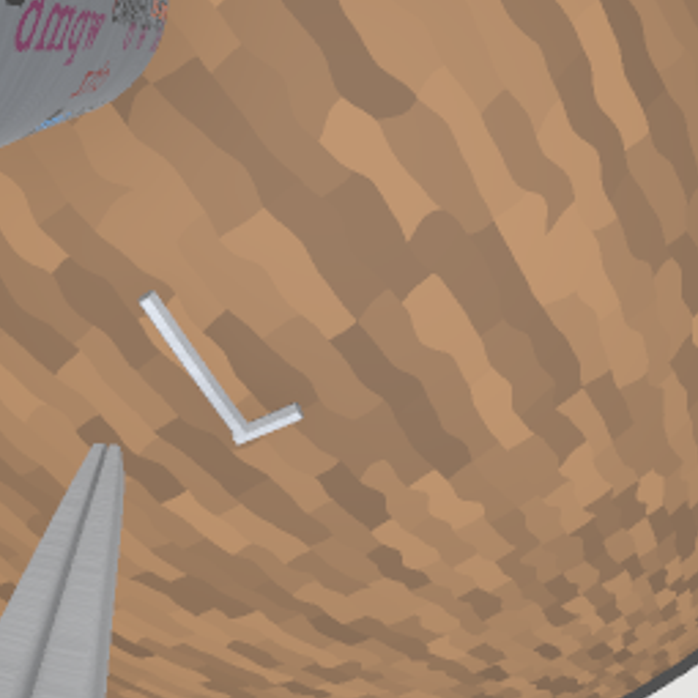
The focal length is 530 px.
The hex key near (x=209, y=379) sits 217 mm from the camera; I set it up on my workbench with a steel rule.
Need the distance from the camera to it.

217 mm

